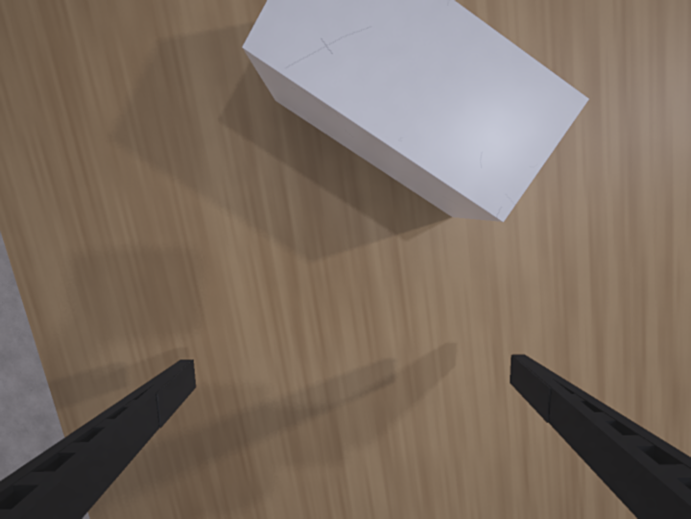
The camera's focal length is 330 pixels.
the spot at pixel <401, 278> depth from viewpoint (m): 0.14
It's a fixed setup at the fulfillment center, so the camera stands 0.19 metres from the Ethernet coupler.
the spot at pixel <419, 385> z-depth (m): 0.14
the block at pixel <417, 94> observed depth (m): 0.09
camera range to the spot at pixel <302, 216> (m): 0.13
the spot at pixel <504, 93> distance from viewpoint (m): 0.09
